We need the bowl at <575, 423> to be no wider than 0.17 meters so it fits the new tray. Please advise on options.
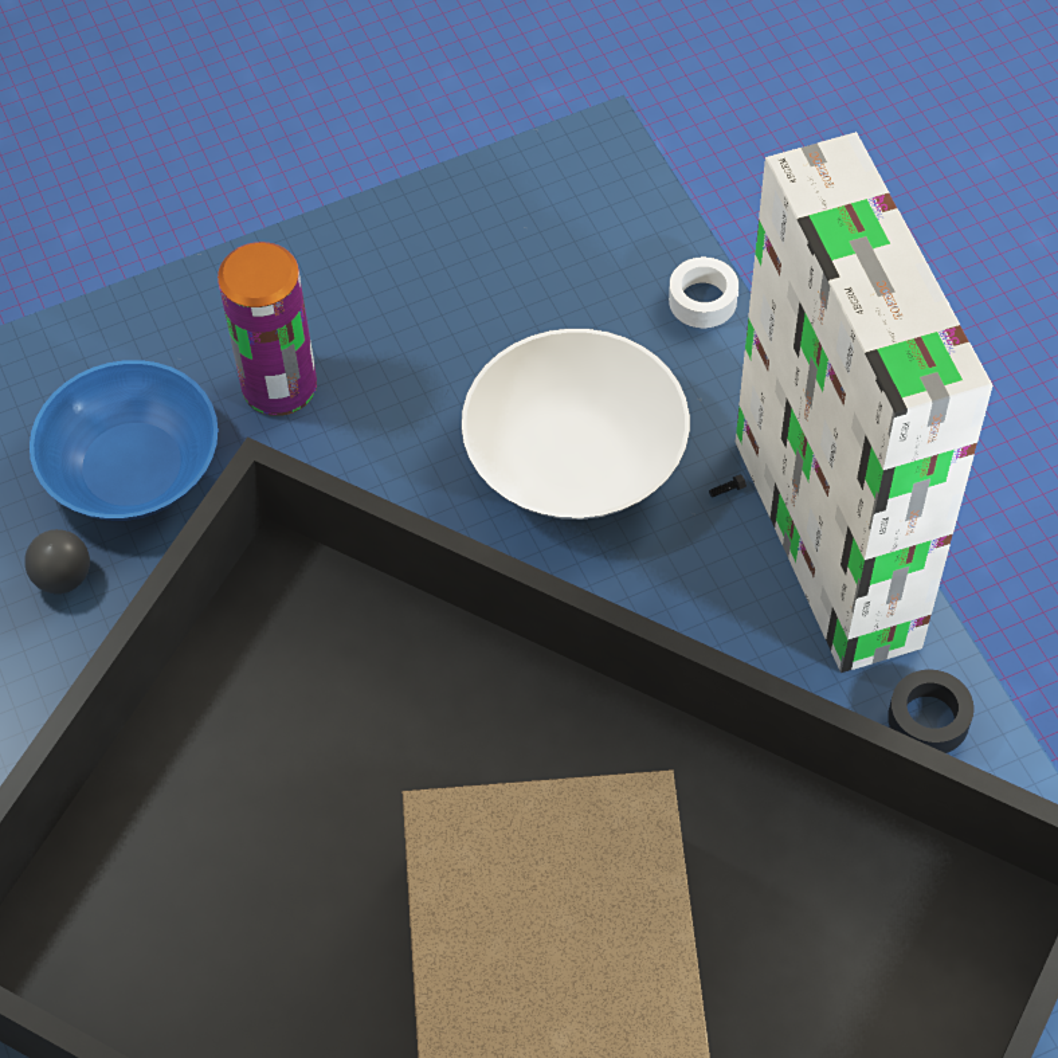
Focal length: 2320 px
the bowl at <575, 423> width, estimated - 0.15 meters.
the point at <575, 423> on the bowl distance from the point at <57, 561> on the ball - 0.36 meters.
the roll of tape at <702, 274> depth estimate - 1.64 meters.
